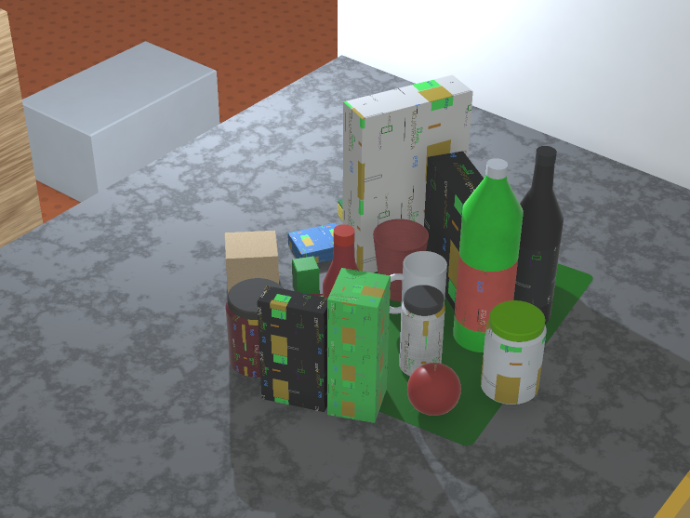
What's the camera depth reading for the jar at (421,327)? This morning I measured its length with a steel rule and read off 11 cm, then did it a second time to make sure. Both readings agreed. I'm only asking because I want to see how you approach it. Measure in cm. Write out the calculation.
Actual span ≈ 11.0 cm (from the question)
Edge pixels: (419, 365), (424, 284)
Apparent span = √((424 - 419)² + (365 - 284)²) = 81 px
Focal length ≈ 1260 px
Distance = focal length × actual span / apparent span = 1260 × 11.0 / 81 = 171.1 cm
